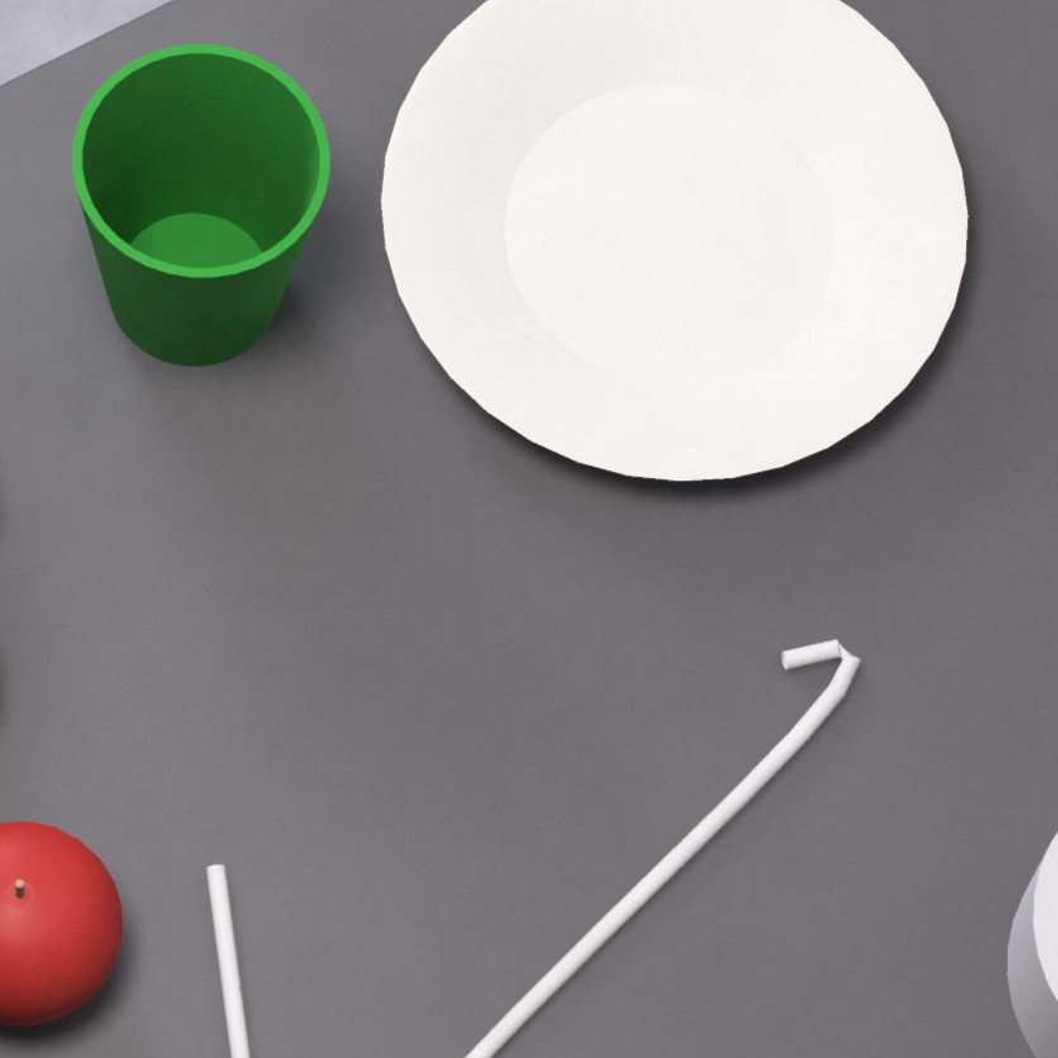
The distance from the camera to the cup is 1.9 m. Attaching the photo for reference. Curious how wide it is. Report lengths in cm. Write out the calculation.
Distance = 190.0 cm (as stated)
Endpoints: (73, 151), (302, 247)
Span in the image = √((302 − 73)² + (247 − 151)²) = 248 px
Focal length ≈ 5600 px
Real span = distance × span in the image / focal length = 190.0 × 248 / 5600 = 8.4 cm
